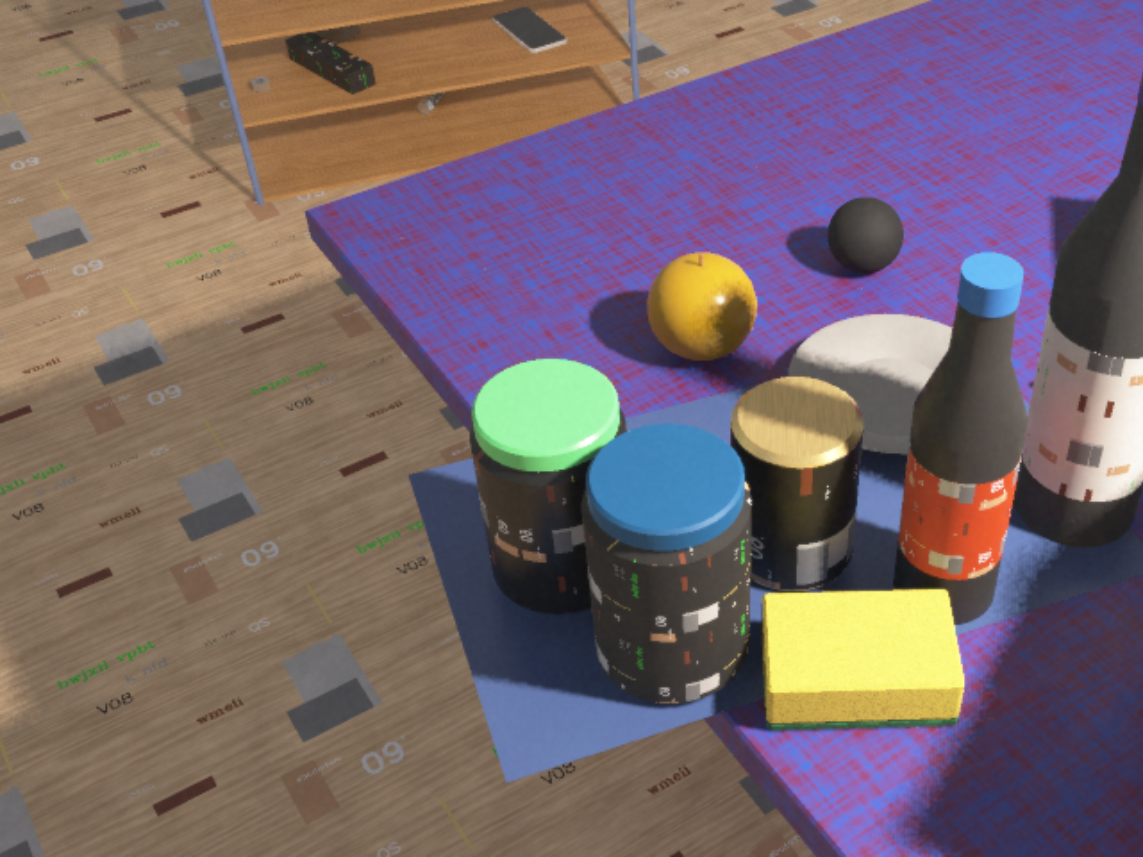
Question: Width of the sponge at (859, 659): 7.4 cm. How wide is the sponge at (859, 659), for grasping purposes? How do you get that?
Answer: Physical size = 7.4 cm (as stated)
There's nothing to calculate: the width is 7.4 cm.
